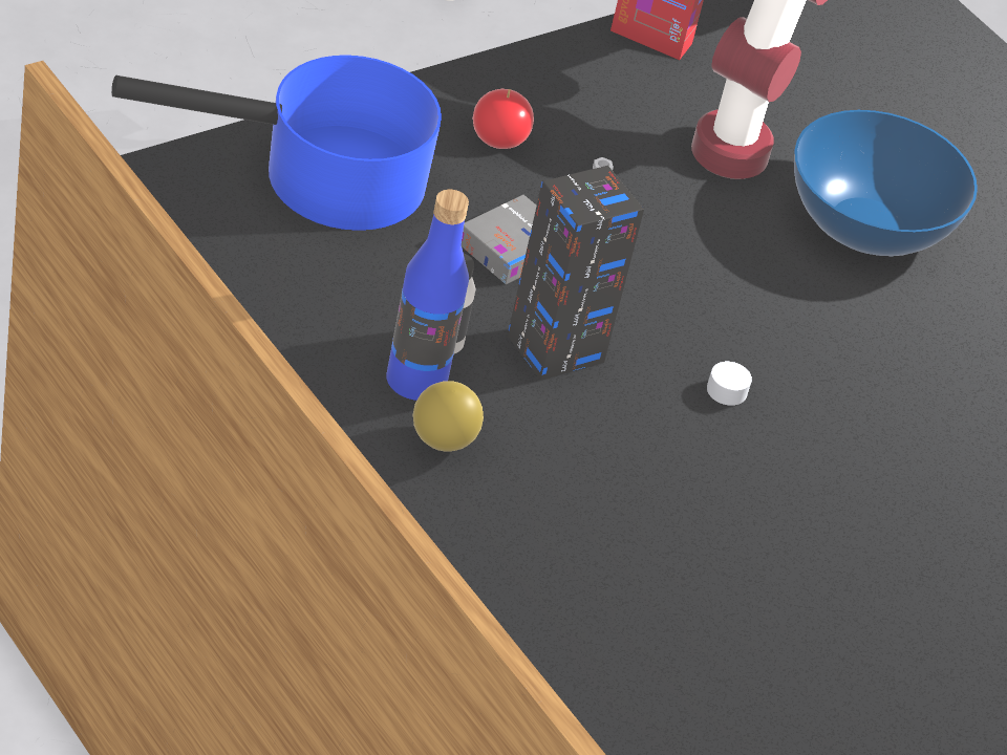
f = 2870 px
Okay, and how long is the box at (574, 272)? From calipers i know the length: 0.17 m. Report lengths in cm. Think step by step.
Actual size = 17.0 cm (given)
Answer: 17.0 cm
